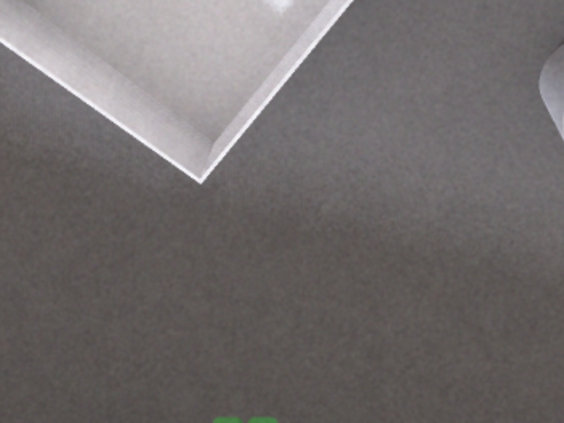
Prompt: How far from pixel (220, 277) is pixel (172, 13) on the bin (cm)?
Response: 21.3 cm

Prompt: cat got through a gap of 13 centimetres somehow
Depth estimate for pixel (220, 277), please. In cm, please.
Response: 50.7 cm

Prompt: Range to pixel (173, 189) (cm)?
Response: 47 cm

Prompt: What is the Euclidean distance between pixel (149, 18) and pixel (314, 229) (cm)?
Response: 19.7 cm

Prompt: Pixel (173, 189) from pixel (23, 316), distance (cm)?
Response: 18.8 cm

